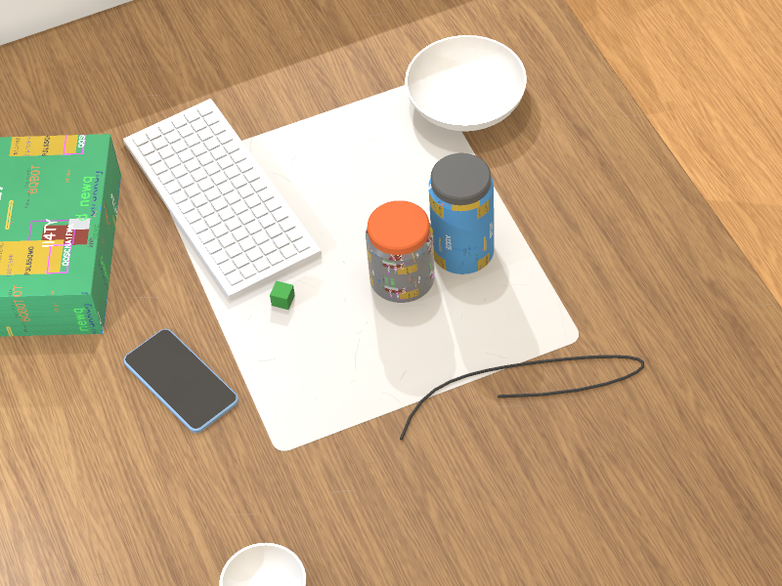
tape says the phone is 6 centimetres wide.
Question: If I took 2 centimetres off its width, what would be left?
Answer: 4 centimetres

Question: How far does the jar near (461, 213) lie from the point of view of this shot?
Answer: 185 centimetres

